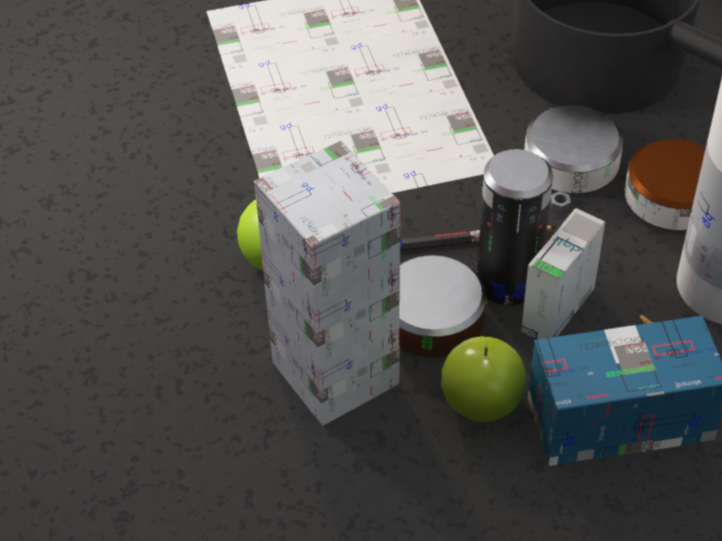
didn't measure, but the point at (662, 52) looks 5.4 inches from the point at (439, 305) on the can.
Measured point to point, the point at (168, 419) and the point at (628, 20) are 24.7 inches apart.
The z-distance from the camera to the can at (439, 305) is 44.4 inches.
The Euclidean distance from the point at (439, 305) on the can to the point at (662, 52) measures 13.5 inches.
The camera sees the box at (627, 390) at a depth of 40.3 inches.
